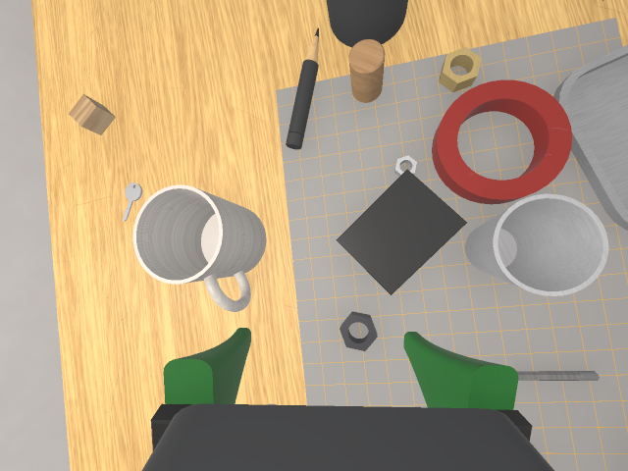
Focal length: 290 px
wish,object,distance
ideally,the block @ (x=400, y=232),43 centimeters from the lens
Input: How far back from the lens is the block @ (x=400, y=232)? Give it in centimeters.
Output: Looks like 22 centimeters.
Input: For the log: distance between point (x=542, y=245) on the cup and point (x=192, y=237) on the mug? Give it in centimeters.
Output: They're about 33 centimeters apart.
